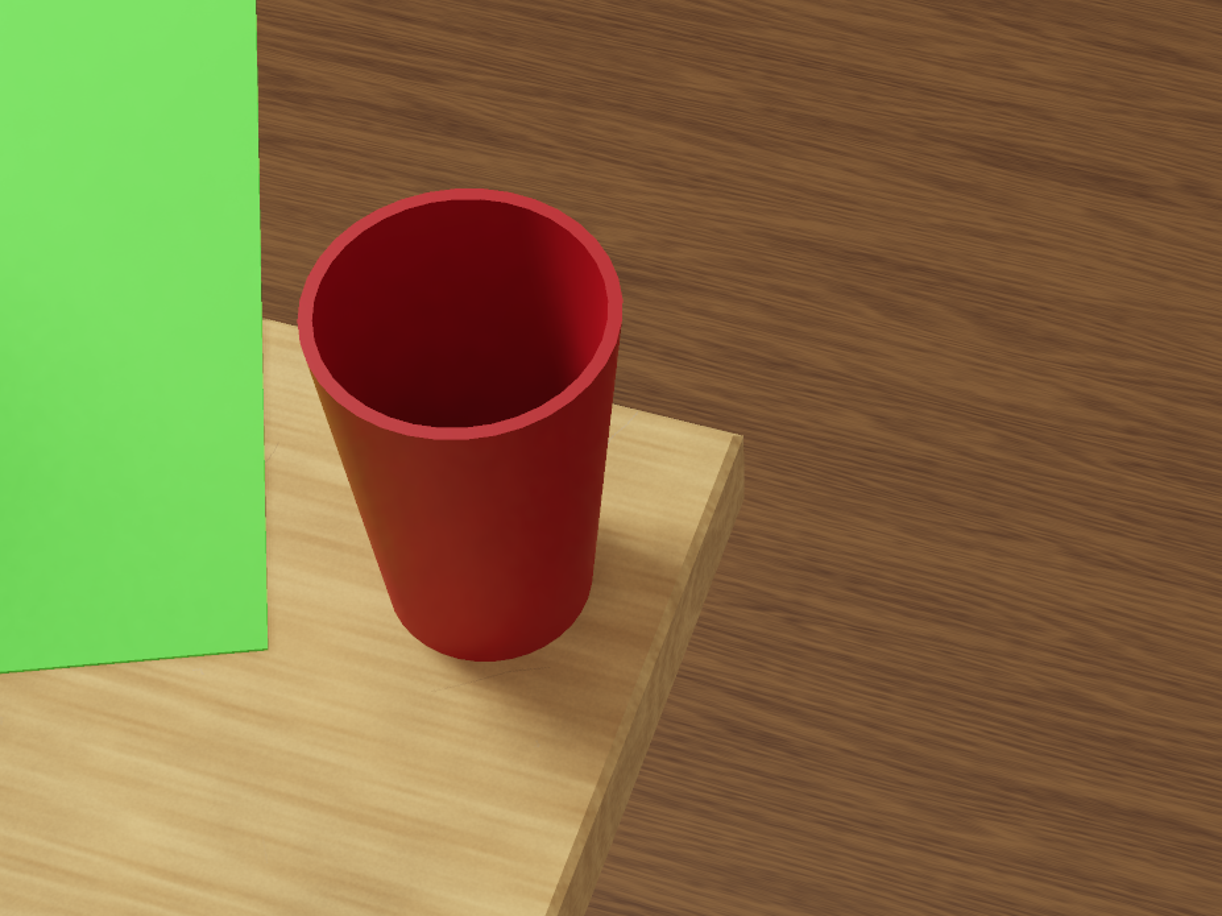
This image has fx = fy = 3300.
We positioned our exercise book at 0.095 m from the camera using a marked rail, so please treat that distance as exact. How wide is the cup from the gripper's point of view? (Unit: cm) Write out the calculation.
Distance: about 68.0 cm
Edge pixels: (344, 469), (615, 373)
Size in the image = sqrt((615 - 344)^2 + (469 - 373)^2) = 288 px
Physical size = distance * size in the image / focal length = 68.0 * 288 / 3300 = 5.9 cm
